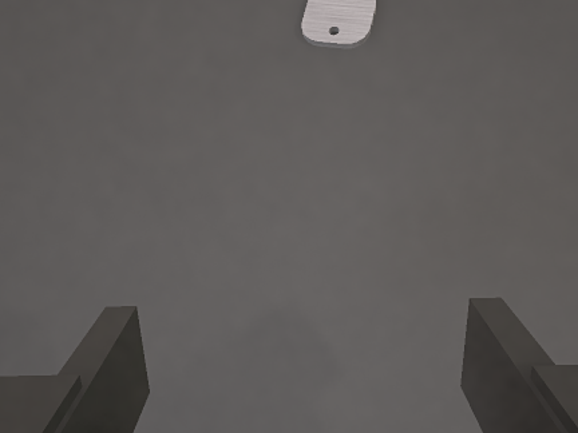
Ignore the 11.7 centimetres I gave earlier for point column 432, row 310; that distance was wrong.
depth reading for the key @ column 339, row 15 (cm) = 18.9
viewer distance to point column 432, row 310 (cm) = 15.2
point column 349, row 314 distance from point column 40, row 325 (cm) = 10.8
